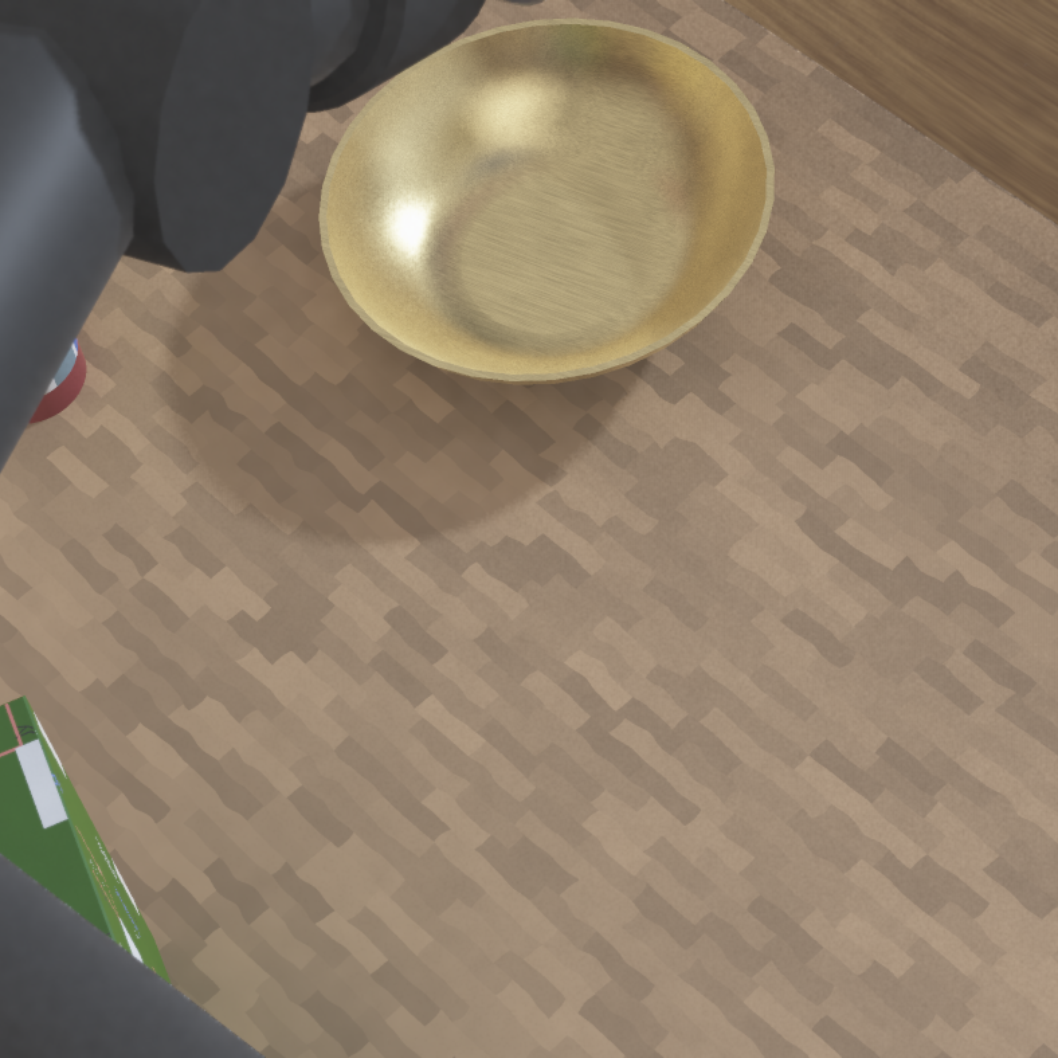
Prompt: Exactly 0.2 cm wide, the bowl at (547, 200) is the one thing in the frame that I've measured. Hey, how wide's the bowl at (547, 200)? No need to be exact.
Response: It looks closer to 0.2 metres, so I'd double-check that 0.2 cm.

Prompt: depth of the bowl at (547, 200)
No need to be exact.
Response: 1.2 metres

